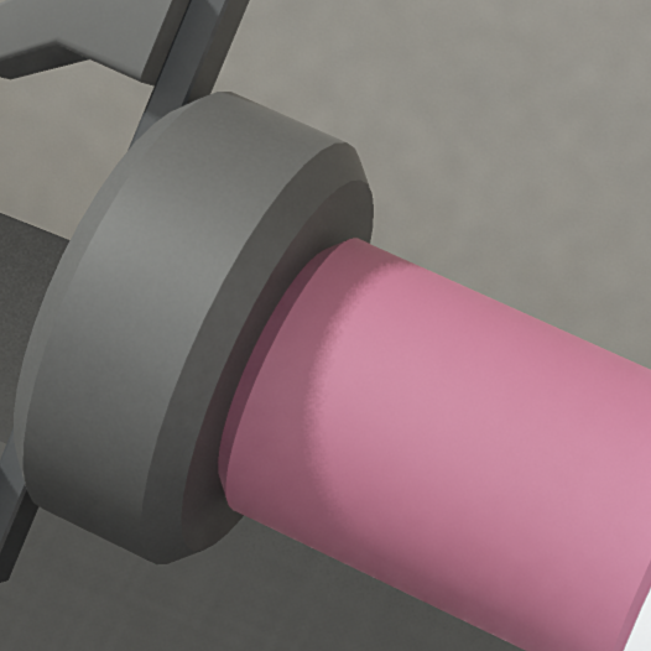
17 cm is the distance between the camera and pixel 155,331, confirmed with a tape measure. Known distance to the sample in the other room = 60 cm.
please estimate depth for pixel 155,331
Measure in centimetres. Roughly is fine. 17 cm.
